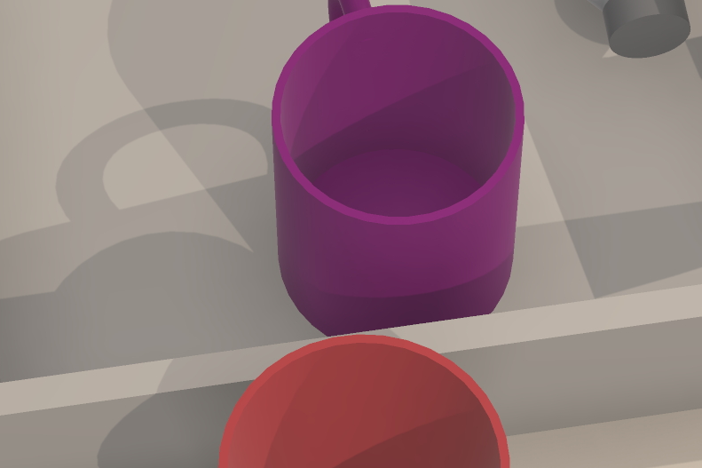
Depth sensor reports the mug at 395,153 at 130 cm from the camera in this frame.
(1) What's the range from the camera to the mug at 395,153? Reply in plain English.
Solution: It's 130 cm, as stated.
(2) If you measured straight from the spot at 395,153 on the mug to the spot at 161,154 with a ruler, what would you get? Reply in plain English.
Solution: 8.8 cm
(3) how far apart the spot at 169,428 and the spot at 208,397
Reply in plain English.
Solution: I get 2.5 cm.
